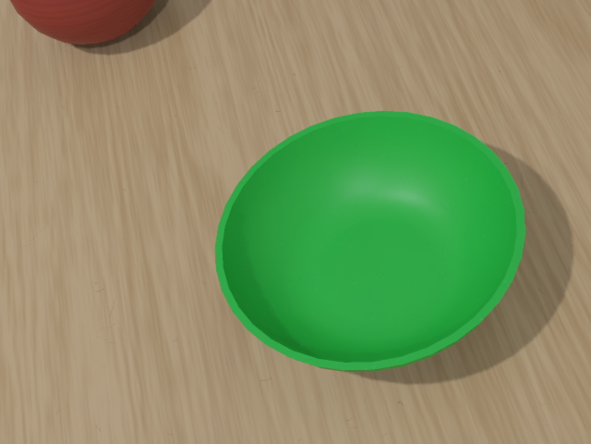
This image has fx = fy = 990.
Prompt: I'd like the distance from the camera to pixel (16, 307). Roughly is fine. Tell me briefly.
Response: About 43 centimeters.

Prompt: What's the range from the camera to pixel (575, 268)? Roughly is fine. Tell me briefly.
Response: 39 centimeters, roughly.

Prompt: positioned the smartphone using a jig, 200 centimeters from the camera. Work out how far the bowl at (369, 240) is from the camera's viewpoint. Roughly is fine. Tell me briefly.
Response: Its depth is about 41 centimeters.

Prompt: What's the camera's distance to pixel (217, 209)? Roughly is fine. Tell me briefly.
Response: Somewhere near 44 centimeters.

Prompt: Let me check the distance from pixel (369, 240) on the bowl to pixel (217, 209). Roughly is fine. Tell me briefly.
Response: It's about 7 centimeters.

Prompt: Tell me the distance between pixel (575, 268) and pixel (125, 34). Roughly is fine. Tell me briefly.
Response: 27 centimeters or so.

